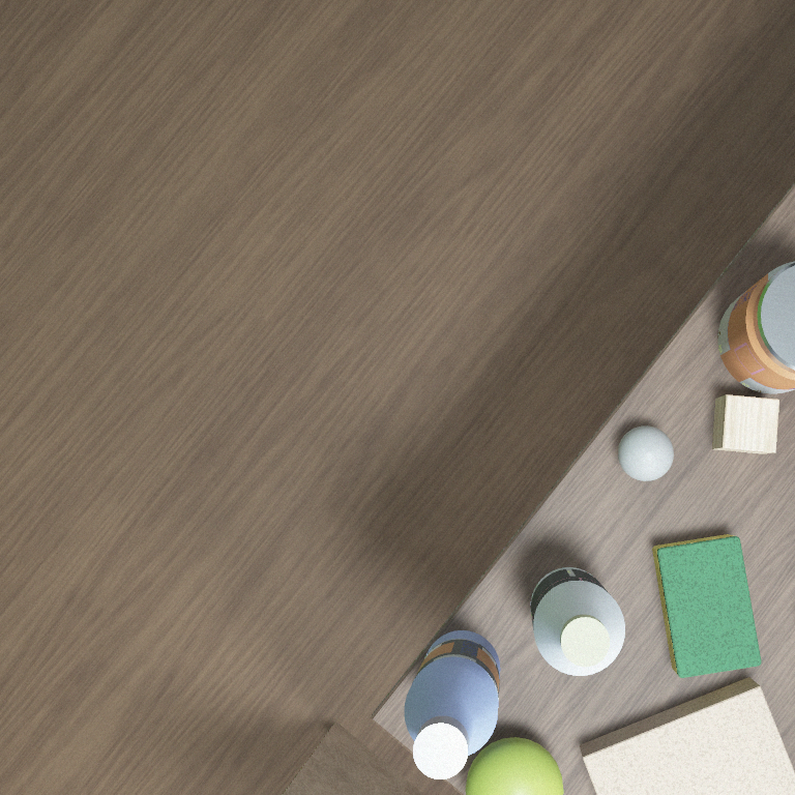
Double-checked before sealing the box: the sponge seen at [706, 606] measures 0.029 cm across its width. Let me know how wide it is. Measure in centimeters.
About 6.6 cm, going by the photo. Is 0.029 cm a typo?
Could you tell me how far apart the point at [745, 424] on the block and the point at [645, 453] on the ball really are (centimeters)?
approximately 7.9 cm
